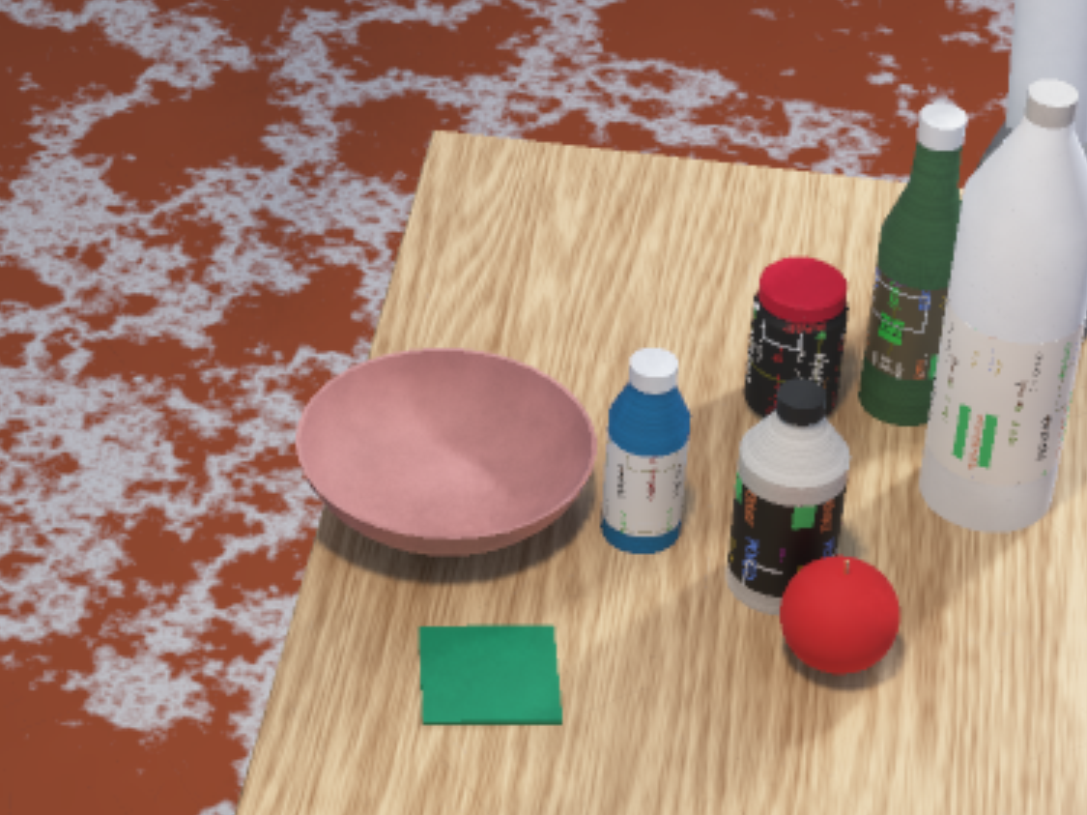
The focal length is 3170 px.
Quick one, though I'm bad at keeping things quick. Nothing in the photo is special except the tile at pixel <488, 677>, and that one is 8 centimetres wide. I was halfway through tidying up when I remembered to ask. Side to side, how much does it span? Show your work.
True size ≈ 8.0 cm (given)
No estimate is needed, so the answer is 8.0 cm.
